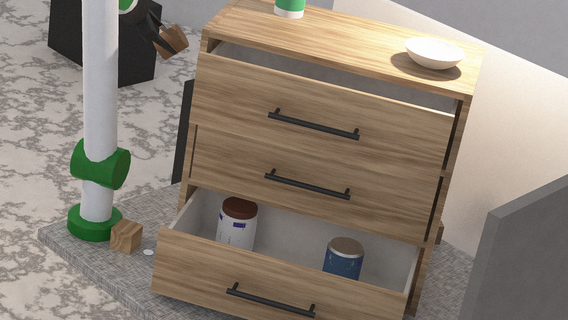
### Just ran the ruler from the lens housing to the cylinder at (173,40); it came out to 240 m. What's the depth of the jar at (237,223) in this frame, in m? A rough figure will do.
2.2 m

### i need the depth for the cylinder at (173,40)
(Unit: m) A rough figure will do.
About 2.4 m, going by the photo. Is 240 m a typo?

